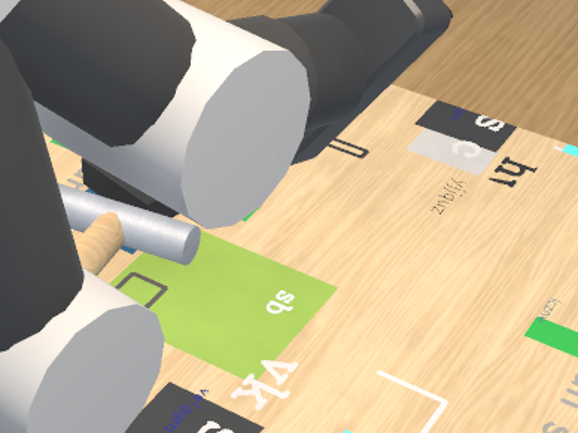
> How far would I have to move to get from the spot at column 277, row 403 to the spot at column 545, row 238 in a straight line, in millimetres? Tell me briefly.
Looks like 238 mm.
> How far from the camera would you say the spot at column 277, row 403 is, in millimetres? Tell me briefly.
Looks like 783 mm.
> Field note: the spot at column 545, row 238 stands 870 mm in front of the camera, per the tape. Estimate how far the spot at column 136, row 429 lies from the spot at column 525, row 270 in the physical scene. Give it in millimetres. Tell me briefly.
Straight line: 270 mm.
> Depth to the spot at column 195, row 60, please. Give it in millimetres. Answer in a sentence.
The camera is 519 mm from the spot at column 195, row 60.
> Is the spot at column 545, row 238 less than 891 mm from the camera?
Yes
